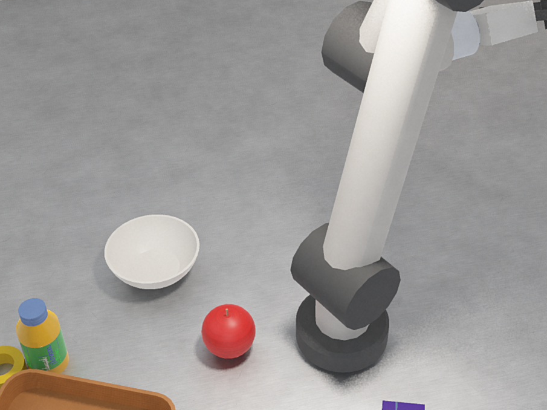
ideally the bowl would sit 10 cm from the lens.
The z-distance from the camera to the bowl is 119.2 cm.
